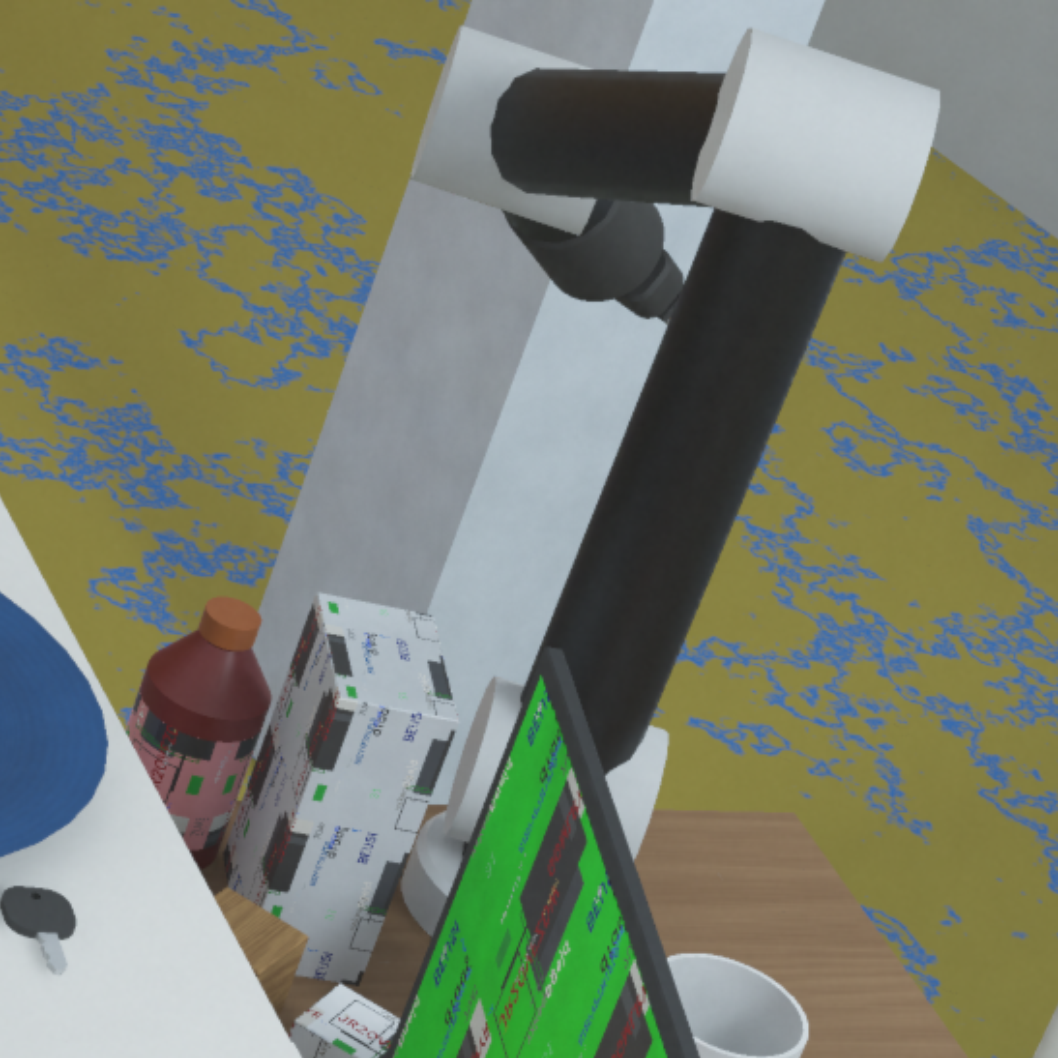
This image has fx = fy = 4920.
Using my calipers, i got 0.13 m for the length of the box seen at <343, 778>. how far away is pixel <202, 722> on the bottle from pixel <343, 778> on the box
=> Around 0.07 m.
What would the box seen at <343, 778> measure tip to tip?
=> 0.13 m.
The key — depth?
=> Around 1.27 m.
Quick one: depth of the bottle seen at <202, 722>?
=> Around 1.92 m.
